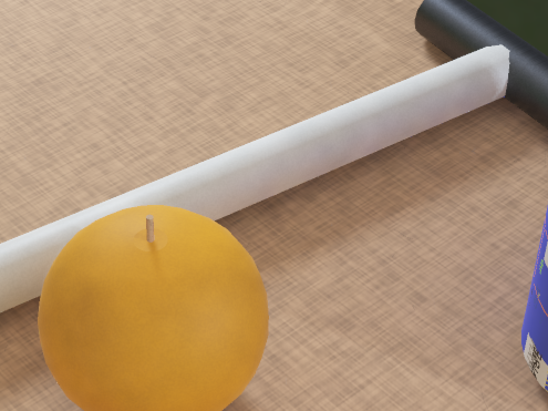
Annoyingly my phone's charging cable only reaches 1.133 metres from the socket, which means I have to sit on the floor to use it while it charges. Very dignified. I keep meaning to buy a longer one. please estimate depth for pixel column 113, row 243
0.452 metres.
